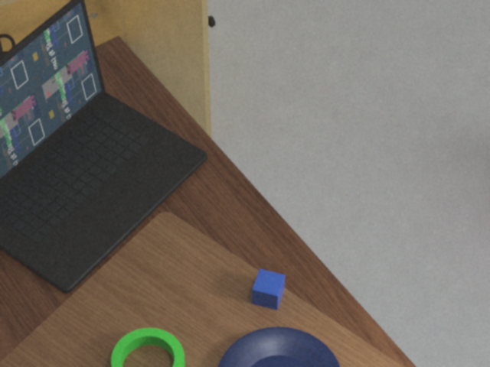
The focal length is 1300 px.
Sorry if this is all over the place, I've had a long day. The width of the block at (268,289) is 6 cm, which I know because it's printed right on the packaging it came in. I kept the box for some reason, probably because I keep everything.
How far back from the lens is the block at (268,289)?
260 cm

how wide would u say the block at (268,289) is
6 cm

